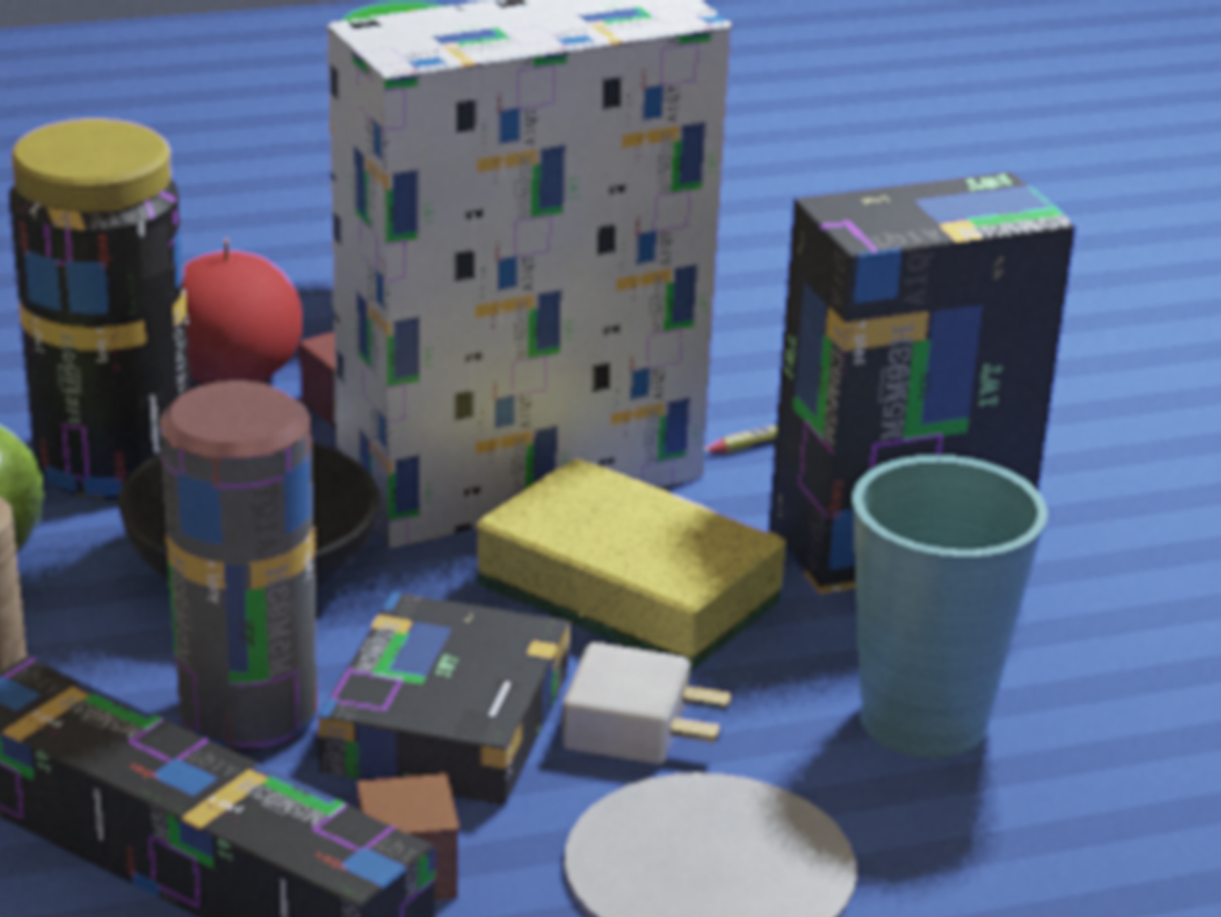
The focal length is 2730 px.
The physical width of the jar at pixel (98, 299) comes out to 6.7 centimeters.
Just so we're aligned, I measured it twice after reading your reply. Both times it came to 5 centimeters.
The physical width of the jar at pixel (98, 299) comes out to 5 centimeters.
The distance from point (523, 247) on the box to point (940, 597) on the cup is 18.1 centimeters.
